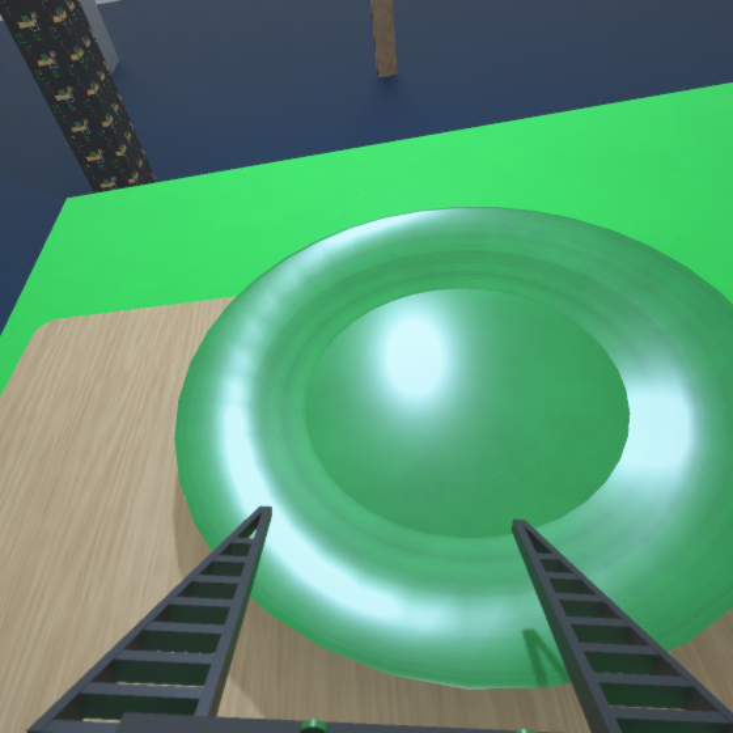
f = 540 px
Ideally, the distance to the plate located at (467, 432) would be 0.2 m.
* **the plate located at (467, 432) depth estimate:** 0.233 m.
